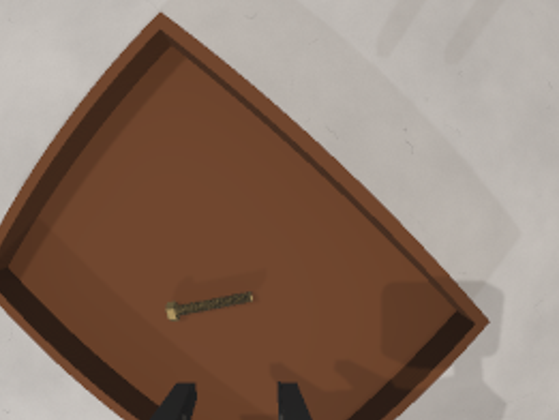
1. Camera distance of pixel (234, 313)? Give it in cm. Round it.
Pixel (234, 313) is at a depth of 16 centimeters.
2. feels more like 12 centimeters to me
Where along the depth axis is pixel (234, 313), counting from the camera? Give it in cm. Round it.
The camera is separated from pixel (234, 313) by 16 centimeters.
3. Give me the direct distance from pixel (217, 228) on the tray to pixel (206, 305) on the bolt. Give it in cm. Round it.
Measured in 3D, the distance from pixel (217, 228) on the tray to pixel (206, 305) on the bolt is 3 centimeters.
